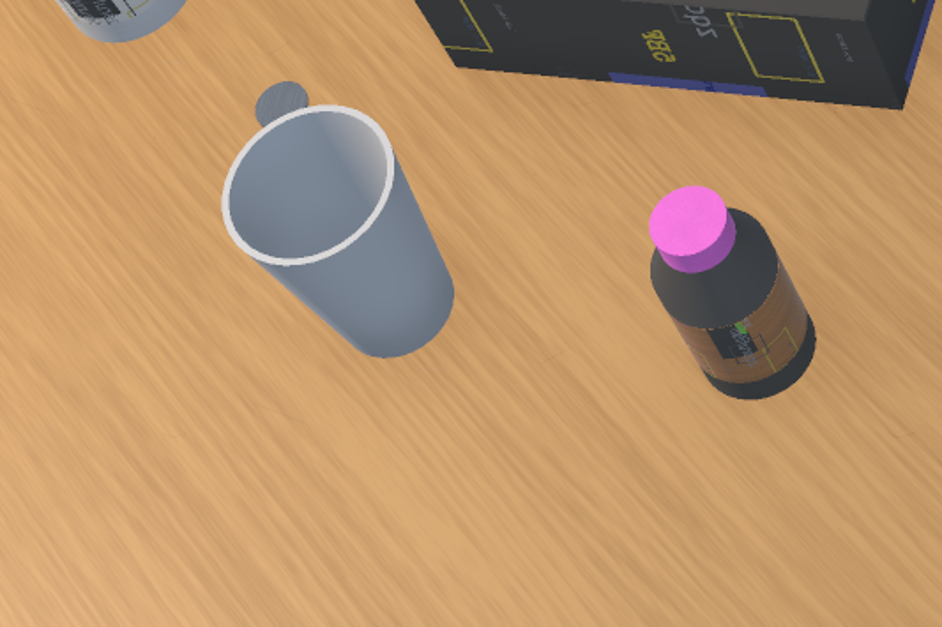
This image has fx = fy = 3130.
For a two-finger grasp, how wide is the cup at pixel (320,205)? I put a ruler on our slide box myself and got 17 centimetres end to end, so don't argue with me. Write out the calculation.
Distance ≈ 122.8 cm
Edges: (294, 292), (401, 170)
Apparent span = √((401 − 294)² + (292 − 170)²) = 162 px
Real span = distance × apparent span ÷ focal length = 122.8 × 162 ÷ 3130 = 6.4 cm
